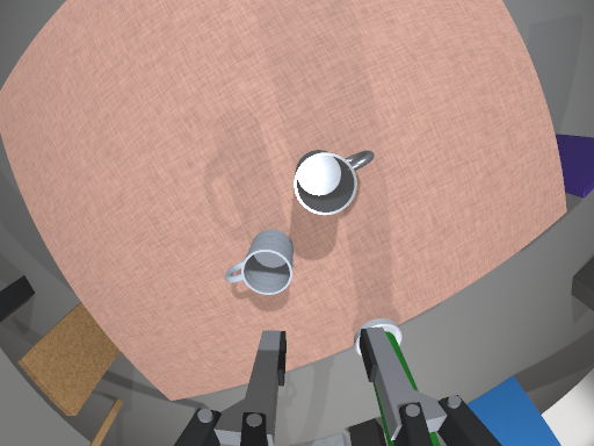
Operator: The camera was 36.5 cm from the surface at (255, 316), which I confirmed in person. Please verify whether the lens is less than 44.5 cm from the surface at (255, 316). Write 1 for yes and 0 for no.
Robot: 1
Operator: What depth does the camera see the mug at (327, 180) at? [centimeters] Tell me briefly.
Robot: 30.6 cm.
